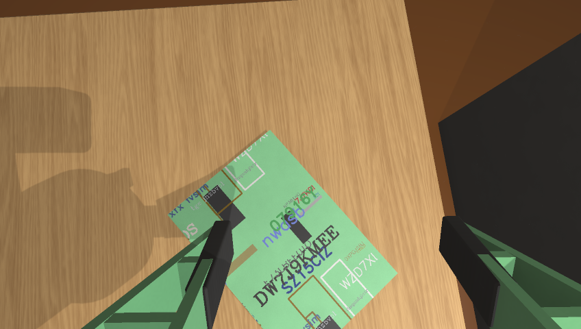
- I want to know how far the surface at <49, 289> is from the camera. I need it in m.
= 0.328
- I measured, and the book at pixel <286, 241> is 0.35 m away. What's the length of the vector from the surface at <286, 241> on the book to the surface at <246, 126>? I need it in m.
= 0.122
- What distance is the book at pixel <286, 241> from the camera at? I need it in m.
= 0.35
